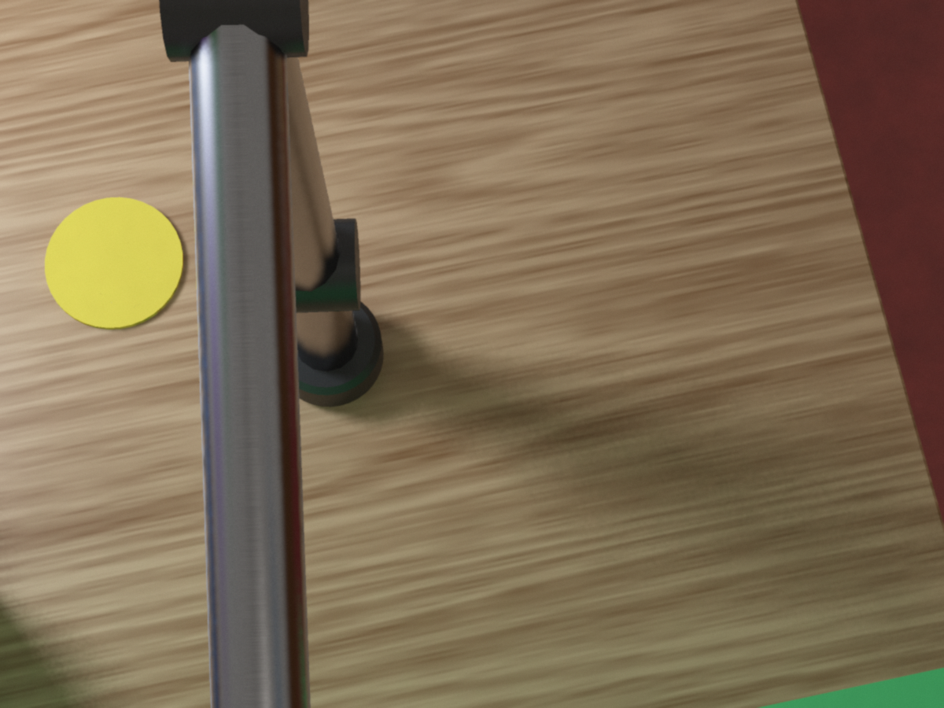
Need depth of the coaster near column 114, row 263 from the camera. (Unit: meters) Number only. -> 1.5
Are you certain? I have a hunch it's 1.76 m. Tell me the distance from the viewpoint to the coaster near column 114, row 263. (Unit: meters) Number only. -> 1.5
